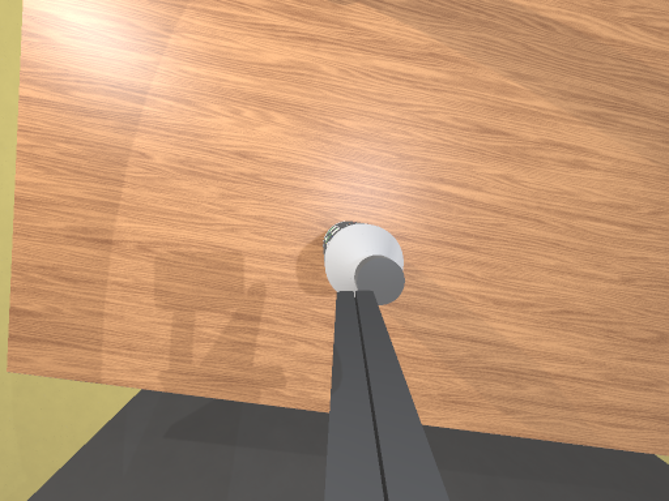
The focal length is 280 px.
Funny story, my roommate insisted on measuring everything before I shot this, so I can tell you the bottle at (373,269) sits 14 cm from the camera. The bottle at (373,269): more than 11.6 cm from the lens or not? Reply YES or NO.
YES

